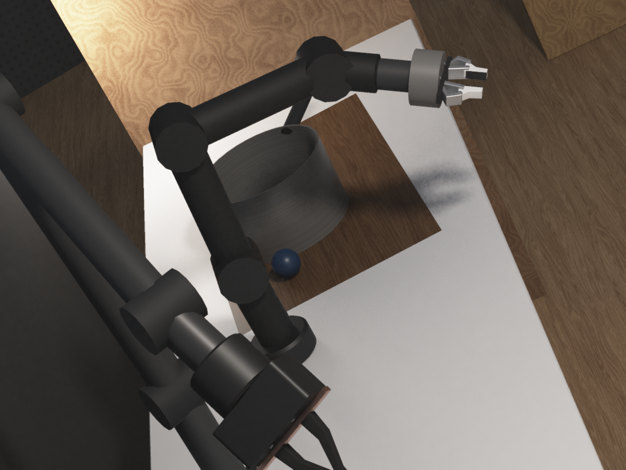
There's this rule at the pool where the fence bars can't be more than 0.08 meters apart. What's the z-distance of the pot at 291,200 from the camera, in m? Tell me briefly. Close to 2.46 m.
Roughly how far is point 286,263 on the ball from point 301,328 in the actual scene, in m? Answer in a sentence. My estimate is 0.19 m.
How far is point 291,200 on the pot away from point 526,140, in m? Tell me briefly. 1.5 m
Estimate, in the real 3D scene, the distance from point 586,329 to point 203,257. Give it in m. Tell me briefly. 0.88 m or so.
